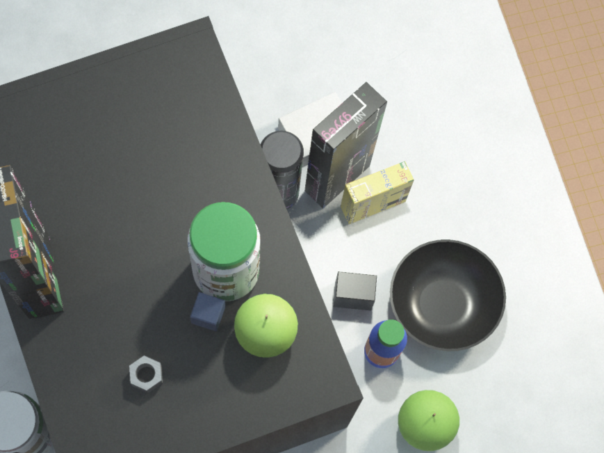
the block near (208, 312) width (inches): 1.2
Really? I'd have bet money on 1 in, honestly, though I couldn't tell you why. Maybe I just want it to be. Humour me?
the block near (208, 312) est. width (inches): 1.2
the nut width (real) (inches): 1.3
